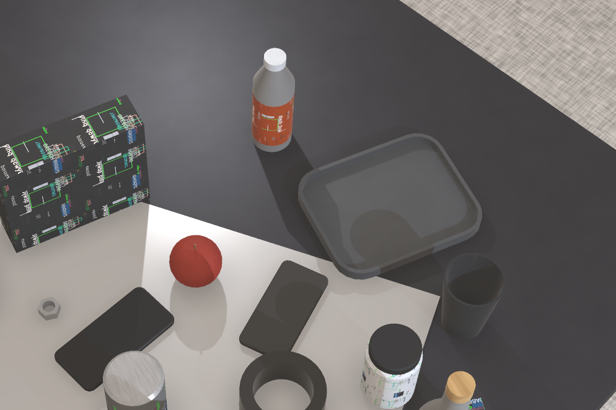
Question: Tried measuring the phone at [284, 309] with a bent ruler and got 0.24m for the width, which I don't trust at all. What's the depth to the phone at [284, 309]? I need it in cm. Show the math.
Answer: True span ≈ 6.8 cm
Endpoints: (261, 298), (306, 323)
Apparent span = √((306 - 261)² + (323 - 298)²) = 51 px
Focal length ≈ 1390 px
Distance from the camera = focal length · true span / apparent span = 1390 · 6.8 / 51 = 185.3 cm
